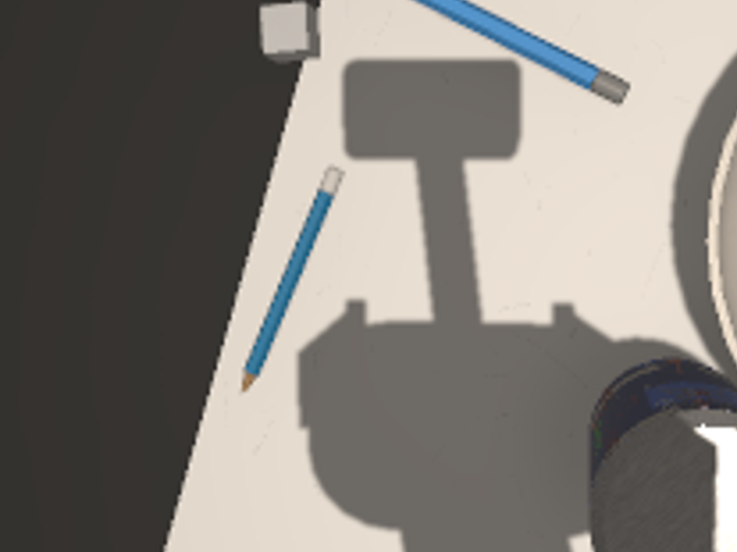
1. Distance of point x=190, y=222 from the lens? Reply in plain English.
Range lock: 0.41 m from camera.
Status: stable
The camera sees point x=190, y=222 at a depth of 0.41 m.
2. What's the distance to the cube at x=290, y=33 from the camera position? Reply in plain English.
The cube at x=290, y=33 sits 0.374 m from the camera.
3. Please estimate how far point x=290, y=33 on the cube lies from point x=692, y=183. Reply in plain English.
A string stretched from point x=290, y=33 on the cube to point x=692, y=183 would measure 0.172 m.
